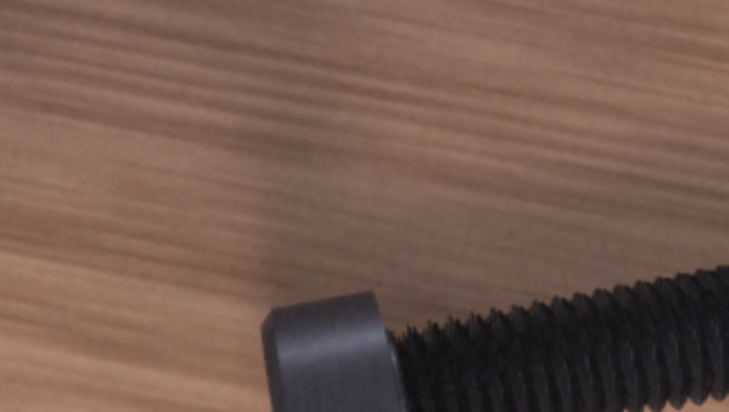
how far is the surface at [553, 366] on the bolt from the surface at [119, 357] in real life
6.8 cm
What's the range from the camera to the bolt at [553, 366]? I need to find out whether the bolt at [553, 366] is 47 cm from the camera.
17.9 cm
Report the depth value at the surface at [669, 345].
17.9 cm
